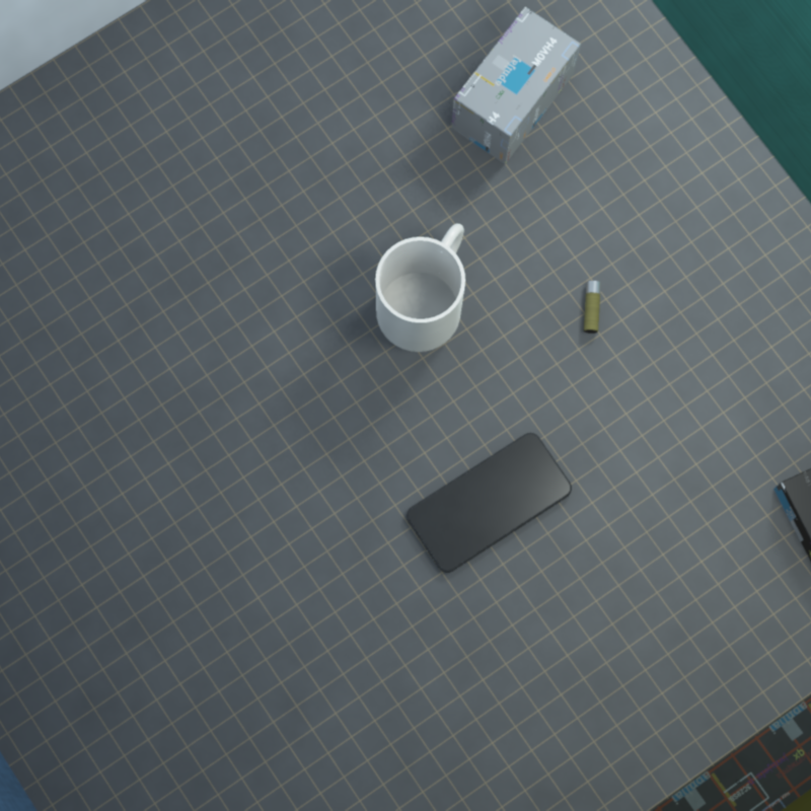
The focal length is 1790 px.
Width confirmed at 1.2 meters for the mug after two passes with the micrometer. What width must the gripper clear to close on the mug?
It looks closer to 0.09 meters, so I'd double-check that 1.2 meters.
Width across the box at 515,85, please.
0.08 meters.
